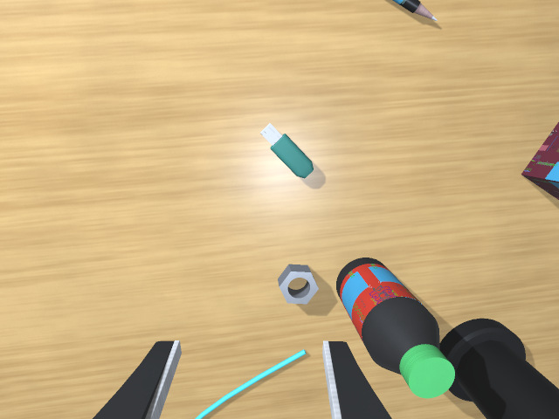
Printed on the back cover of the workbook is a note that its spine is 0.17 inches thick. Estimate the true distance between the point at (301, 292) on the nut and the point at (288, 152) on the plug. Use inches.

5.3 inches.

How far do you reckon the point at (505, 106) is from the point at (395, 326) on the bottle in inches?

8.9 inches.

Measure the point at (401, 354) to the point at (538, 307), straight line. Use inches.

9.5 inches.

